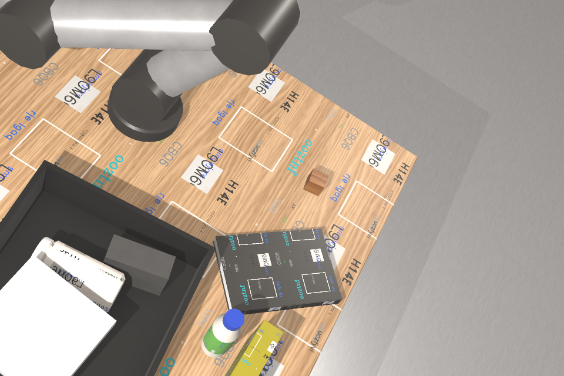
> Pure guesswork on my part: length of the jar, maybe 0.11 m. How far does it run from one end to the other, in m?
about 0.14 m
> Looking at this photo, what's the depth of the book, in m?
about 1.39 m
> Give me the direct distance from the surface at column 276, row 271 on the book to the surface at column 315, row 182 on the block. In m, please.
about 0.2 m
